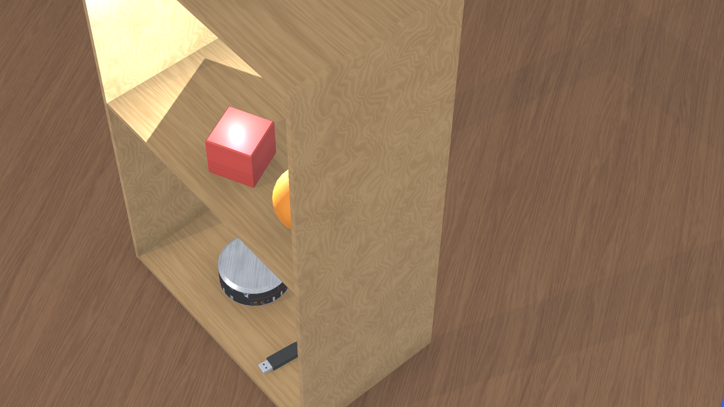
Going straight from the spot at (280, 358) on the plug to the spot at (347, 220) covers 0.35 m.
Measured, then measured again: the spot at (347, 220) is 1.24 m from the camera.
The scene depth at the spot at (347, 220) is 1.24 m.
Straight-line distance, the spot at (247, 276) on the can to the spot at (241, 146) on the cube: 0.3 m.
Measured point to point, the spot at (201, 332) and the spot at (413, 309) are 0.26 m apart.
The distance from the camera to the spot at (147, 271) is 1.62 m.
